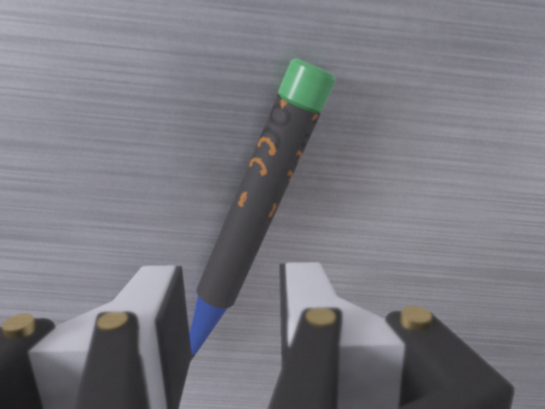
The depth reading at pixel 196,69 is 12.2 cm.
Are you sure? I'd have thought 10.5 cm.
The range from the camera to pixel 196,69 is 12.2 cm.
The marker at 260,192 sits 12.2 cm from the camera.
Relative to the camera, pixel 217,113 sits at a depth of 12.6 cm.
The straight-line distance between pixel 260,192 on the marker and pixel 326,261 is 3.7 cm.
